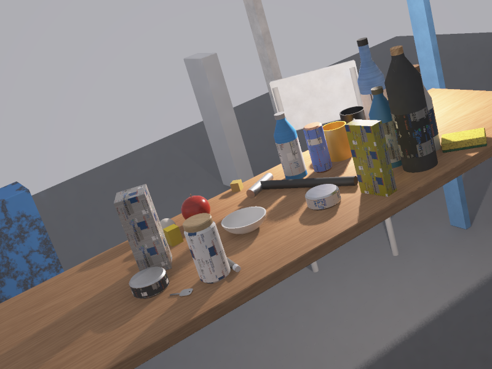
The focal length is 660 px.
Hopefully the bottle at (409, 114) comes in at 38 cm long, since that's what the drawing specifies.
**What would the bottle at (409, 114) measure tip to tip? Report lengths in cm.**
32 cm.

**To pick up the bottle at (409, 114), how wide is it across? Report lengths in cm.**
9 cm.

